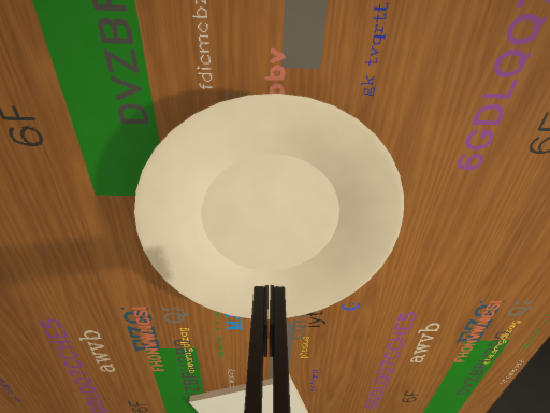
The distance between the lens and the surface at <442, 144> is 0.162m.
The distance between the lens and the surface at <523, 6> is 0.13m.
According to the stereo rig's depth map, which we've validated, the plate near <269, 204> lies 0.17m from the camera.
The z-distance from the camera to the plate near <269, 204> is 0.17m.
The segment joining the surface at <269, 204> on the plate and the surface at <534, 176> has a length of 0.162m.
